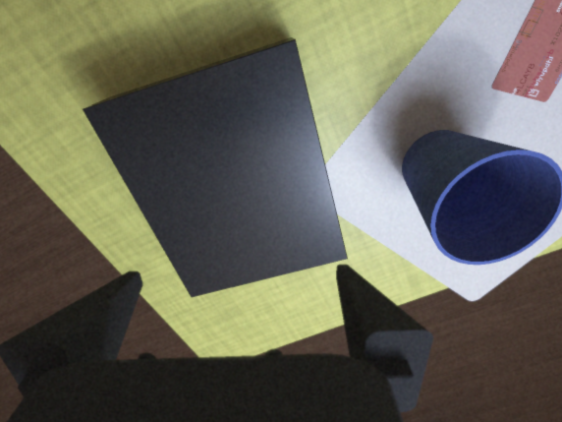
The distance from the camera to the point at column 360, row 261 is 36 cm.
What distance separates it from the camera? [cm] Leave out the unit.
36
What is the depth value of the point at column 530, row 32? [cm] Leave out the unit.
25.5
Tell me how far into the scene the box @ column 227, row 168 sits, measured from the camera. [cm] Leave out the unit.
25.1
